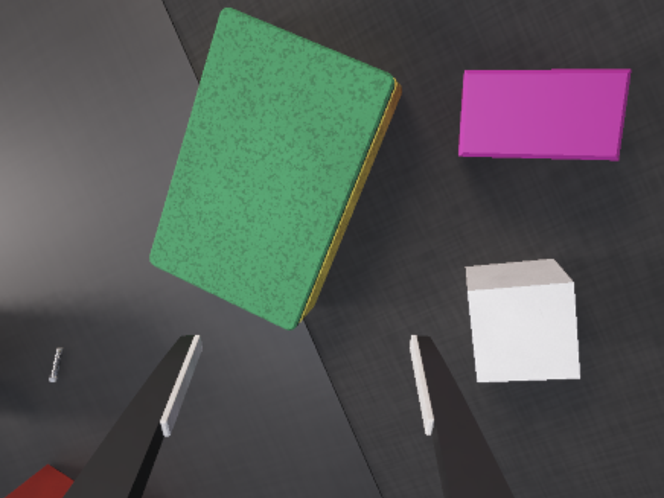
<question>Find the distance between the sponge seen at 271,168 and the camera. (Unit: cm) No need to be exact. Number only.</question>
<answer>19</answer>
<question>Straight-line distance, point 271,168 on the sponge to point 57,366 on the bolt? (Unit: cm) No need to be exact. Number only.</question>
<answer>18</answer>
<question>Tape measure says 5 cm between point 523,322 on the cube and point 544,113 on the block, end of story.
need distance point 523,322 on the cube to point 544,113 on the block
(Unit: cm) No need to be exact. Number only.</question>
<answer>5</answer>
